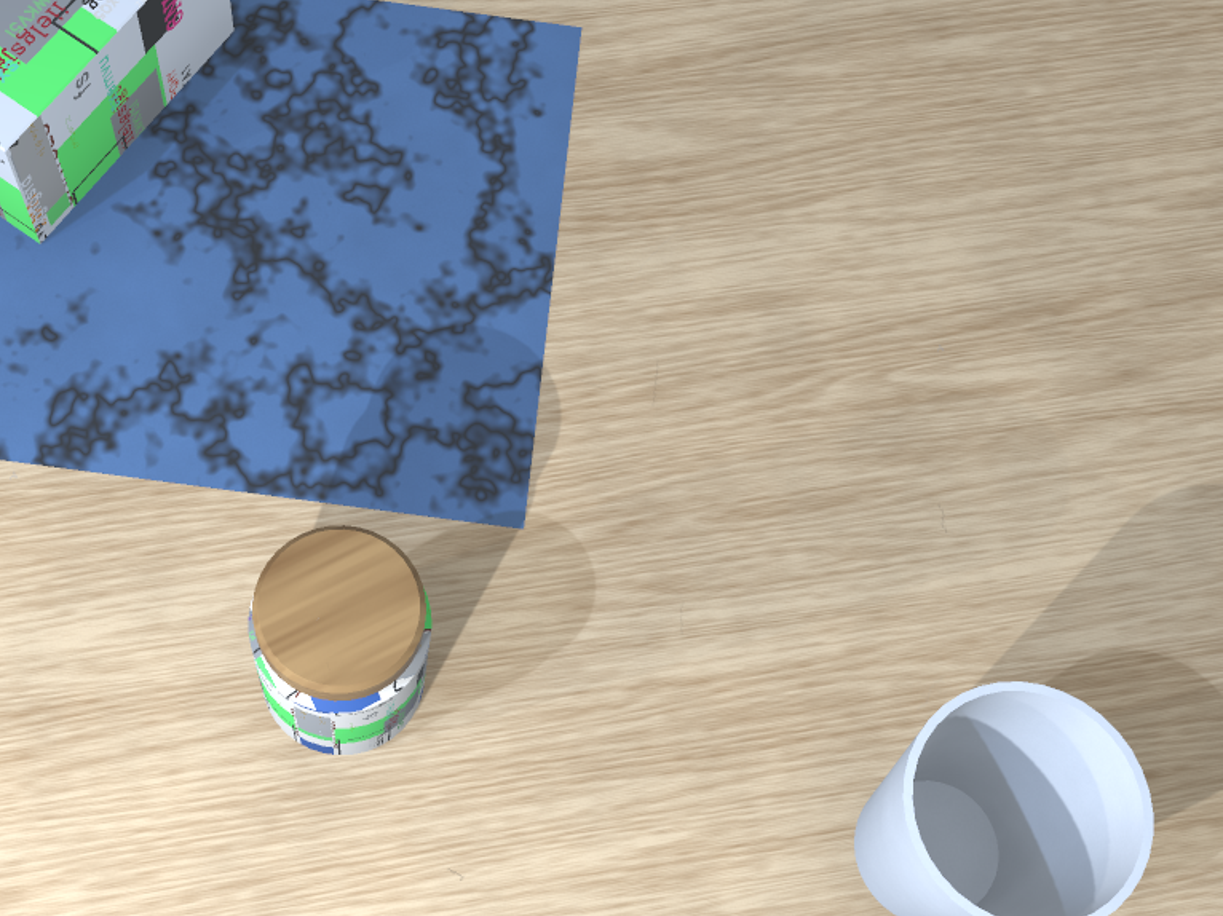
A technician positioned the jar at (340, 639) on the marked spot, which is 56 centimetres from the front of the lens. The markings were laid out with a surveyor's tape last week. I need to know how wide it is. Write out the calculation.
Distance from the camera ≈ 56.0 cm (as stated)
Endpoints: (249, 639), (428, 639)
Size in the image = 428 − 249 = 179 px
Focal length ≈ 1740 px
Real size = distance from the camera × size in the image ÷ focal length = 56.0 × 179 ÷ 1740 = 5.8 cm
